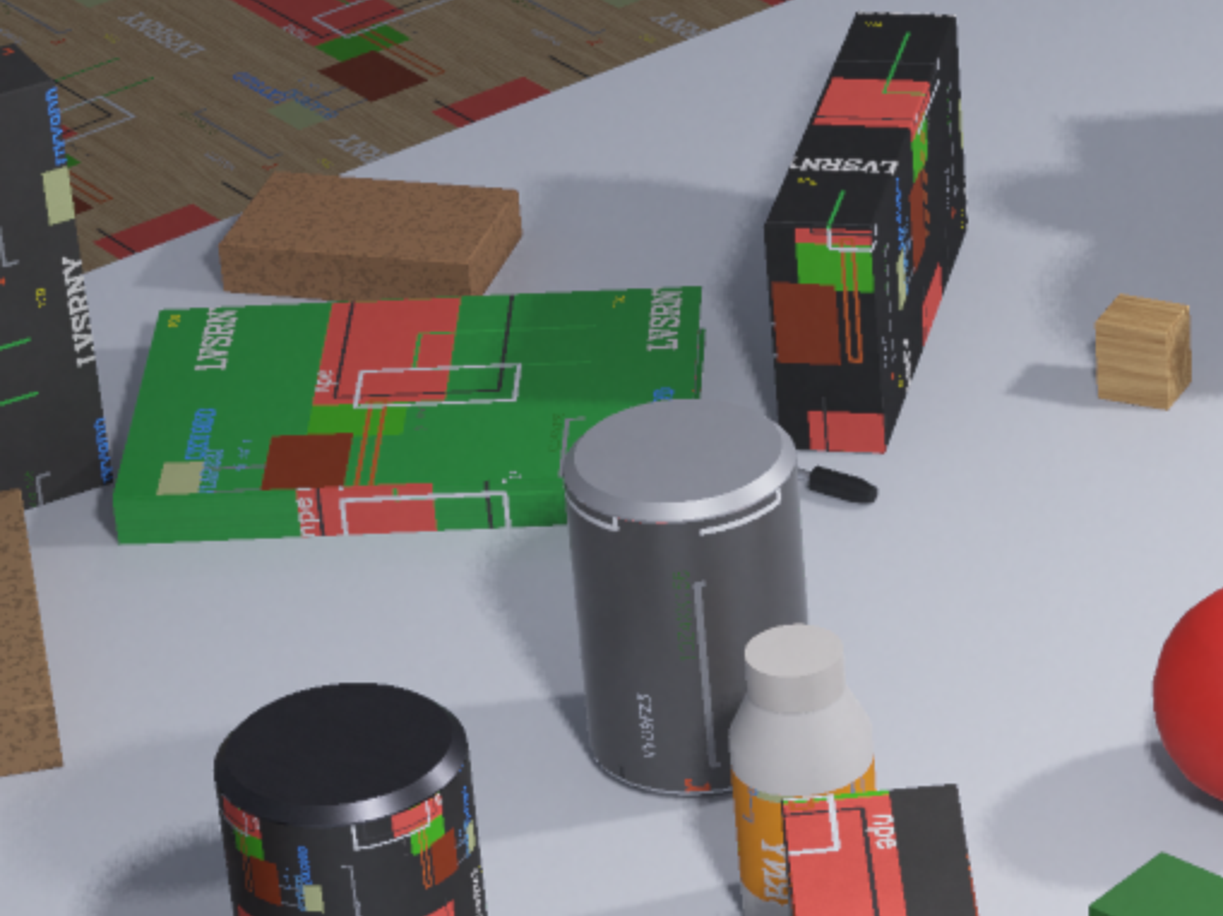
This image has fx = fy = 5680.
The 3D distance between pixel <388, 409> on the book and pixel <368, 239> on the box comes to 0.13 metres.
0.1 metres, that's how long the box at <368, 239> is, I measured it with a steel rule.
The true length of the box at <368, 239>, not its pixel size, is 0.1 metres.
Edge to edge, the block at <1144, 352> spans 0.03 metres.
